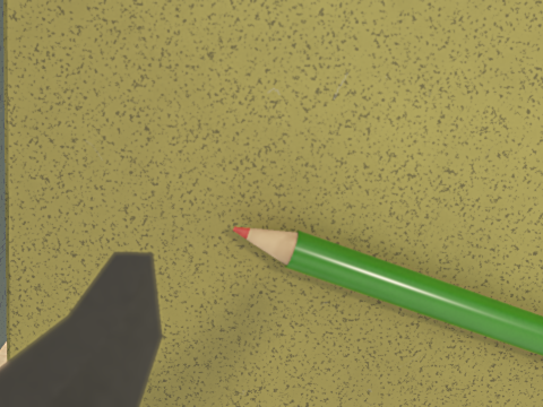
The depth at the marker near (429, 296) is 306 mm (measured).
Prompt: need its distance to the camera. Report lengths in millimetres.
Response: The camera is 306 mm from the marker near (429, 296).

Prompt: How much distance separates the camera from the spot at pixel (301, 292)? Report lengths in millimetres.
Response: The depth is 325 mm.

